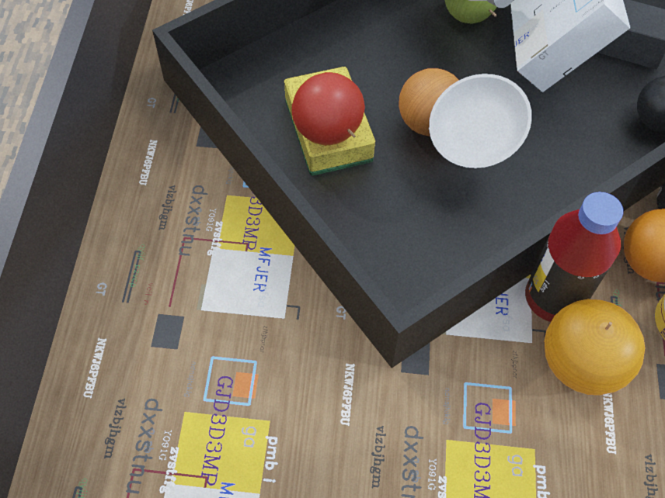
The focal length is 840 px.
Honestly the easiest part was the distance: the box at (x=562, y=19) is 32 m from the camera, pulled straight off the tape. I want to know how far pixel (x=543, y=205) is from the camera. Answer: ~32.2 inches
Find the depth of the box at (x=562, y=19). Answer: I think there's been a mix-up: it looks like 31.6 inches, not 32 m.
